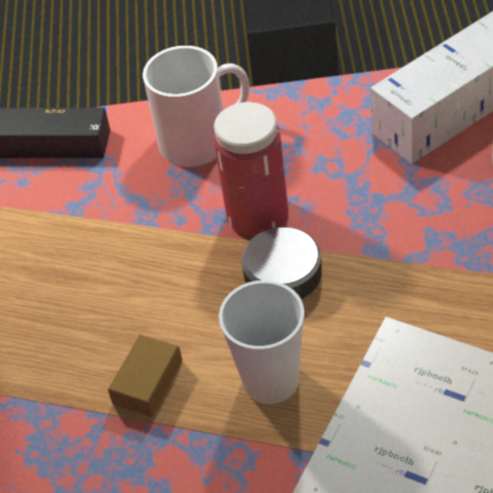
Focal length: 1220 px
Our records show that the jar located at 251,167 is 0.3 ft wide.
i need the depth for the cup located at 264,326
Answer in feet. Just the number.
5.3

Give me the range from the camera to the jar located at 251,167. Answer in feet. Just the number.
5.6

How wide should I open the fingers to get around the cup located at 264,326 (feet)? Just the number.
0.3

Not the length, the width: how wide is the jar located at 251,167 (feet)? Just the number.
0.3

